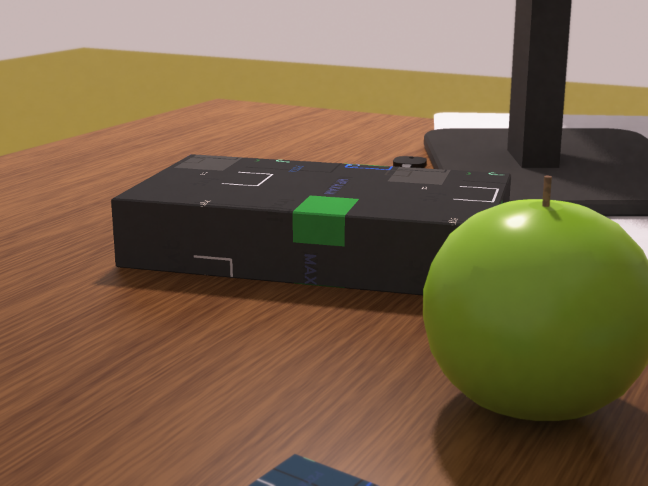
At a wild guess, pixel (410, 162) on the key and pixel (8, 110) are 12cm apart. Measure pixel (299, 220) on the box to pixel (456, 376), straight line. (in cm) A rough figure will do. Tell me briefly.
Pixel (299, 220) on the box and pixel (456, 376) are 15cm apart.

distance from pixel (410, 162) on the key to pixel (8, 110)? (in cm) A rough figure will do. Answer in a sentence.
The 3D distance between pixel (410, 162) on the key and pixel (8, 110) comes to 399cm.

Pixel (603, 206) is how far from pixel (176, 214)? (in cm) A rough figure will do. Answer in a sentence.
In the real scene, pixel (176, 214) and pixel (603, 206) are separated by 26cm, point to point.

